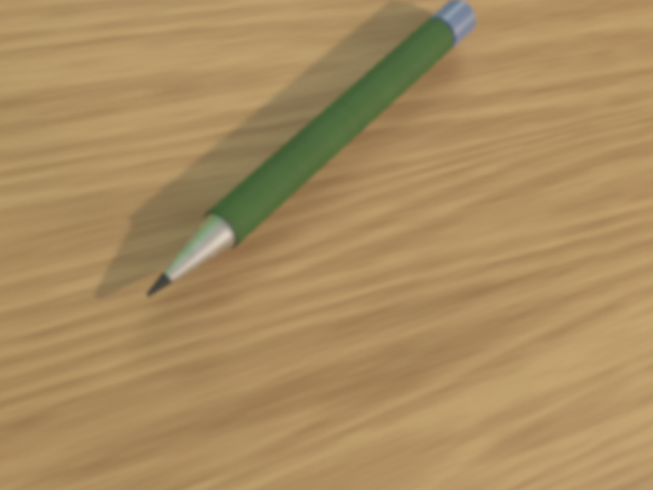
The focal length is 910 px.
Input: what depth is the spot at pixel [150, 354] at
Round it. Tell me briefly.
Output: 0.16m from the camera.
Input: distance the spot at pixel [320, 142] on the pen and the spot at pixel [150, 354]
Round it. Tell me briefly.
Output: The distance is about 0.05m.
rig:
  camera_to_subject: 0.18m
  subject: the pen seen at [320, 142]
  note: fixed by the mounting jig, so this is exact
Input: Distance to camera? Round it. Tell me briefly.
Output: Depth: 0.18m.
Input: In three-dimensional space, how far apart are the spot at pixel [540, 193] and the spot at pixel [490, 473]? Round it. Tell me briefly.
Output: Straight line: 0.07m.
